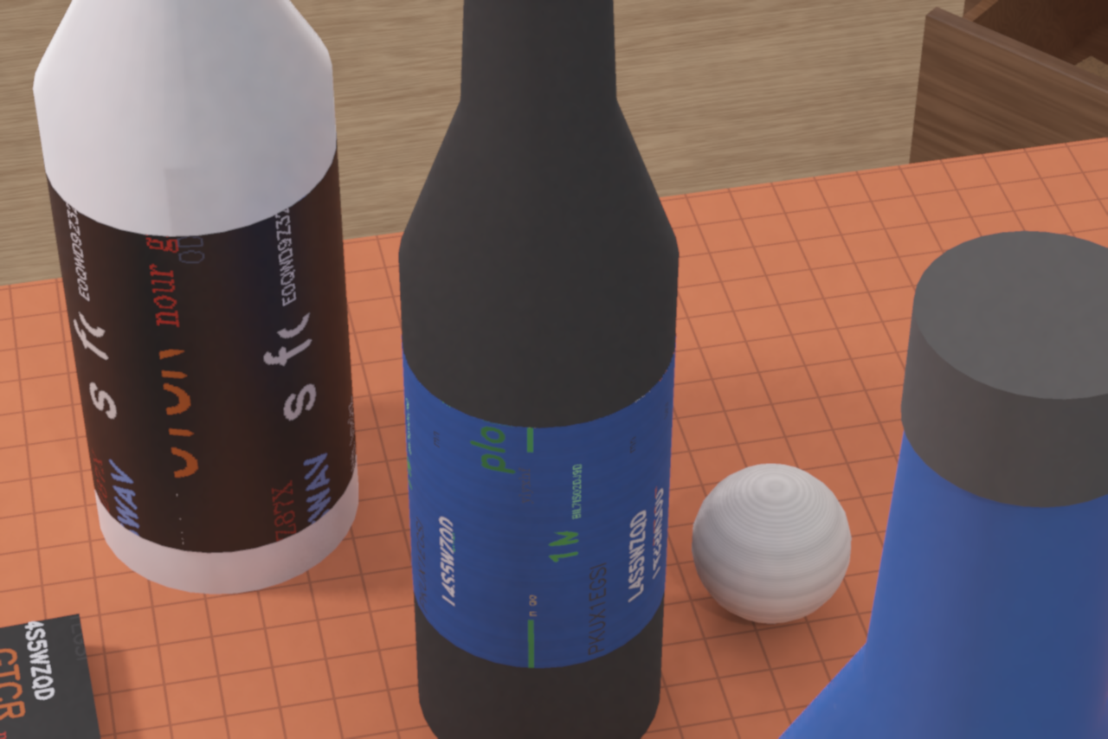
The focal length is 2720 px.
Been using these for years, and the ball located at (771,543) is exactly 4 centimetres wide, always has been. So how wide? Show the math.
Actual span ≈ 4.0 cm (as stated)
Answer: 4.0 cm
